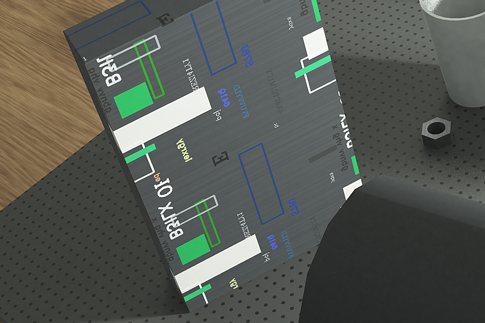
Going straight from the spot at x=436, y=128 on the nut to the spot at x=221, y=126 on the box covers 26.6 cm.
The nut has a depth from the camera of 111.6 cm.
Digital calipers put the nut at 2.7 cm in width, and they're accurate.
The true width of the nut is 2.7 cm.
